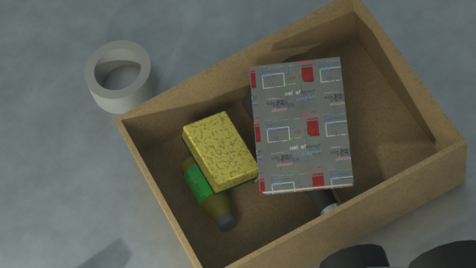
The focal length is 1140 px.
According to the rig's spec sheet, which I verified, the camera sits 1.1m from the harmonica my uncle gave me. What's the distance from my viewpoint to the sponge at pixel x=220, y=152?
About 1.67m.
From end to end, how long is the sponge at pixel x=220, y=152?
0.12m.
